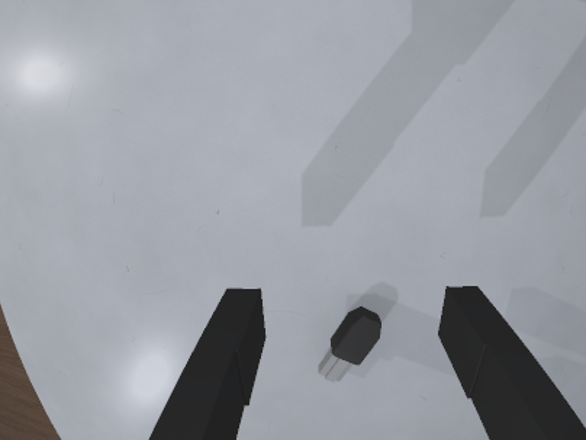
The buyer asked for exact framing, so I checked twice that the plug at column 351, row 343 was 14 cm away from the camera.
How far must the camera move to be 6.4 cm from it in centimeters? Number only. 7.6
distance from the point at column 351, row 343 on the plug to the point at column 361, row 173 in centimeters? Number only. 7.3
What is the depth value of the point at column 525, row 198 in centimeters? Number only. 13.5
